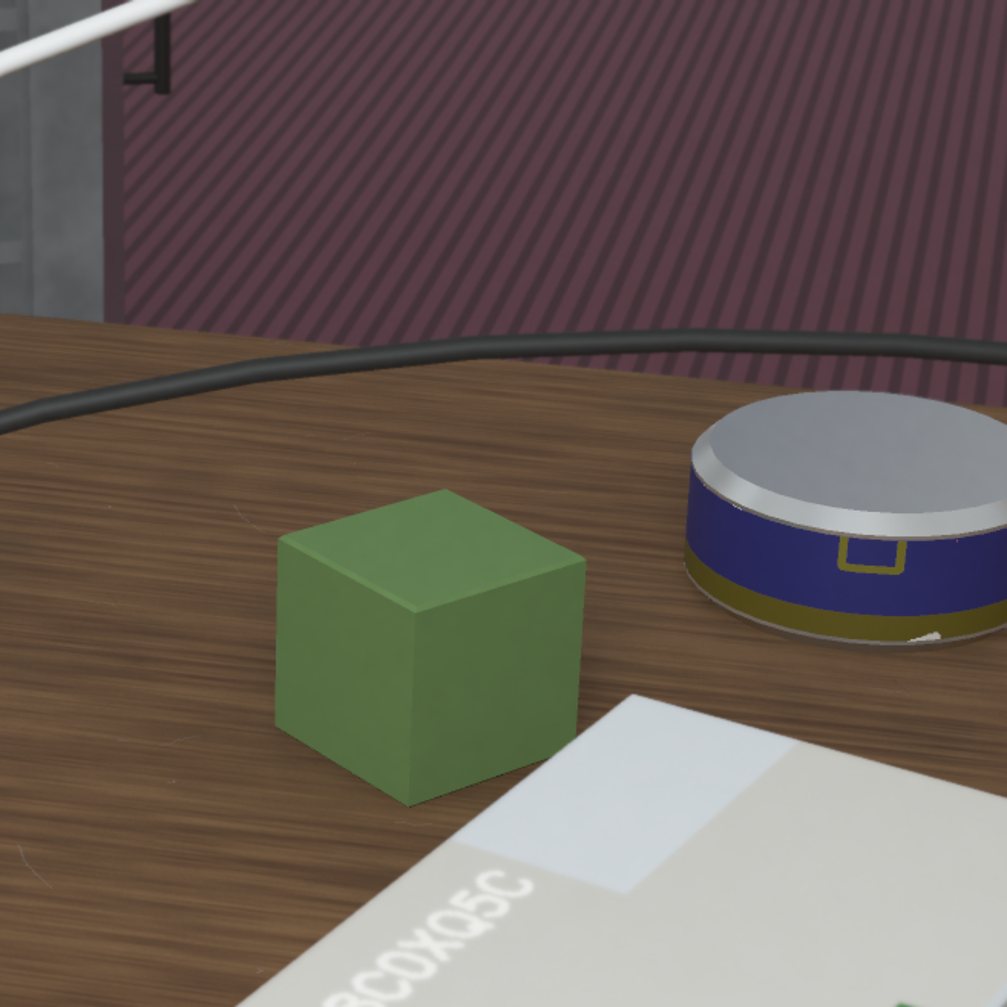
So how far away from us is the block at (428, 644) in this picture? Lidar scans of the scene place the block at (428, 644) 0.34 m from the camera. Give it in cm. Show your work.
Distance = 34.0 cm (from the question)
So the depth is 34.0 cm.
